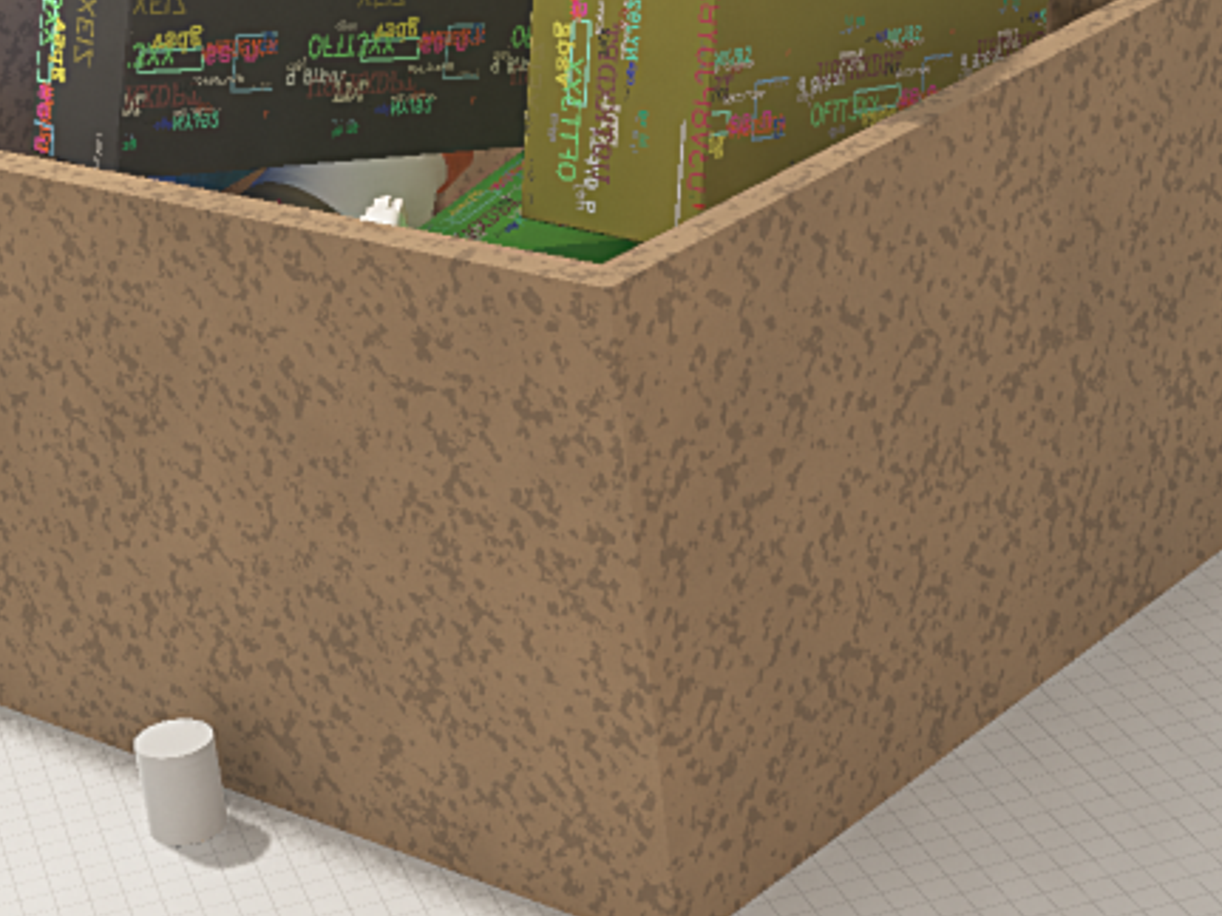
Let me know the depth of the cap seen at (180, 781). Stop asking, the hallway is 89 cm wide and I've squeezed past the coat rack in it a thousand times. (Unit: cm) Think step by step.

True size ≈ 3.3 cm
Endpoints: (170, 720), (191, 844)
Size in the image = √((191 − 170)² + (844 − 720)²) = 126 px
Focal length ≈ 3230 px
Distance from the camera = focal length × true size ÷ size in the image = 3230 × 3.3 ÷ 126 = 84.6 cm
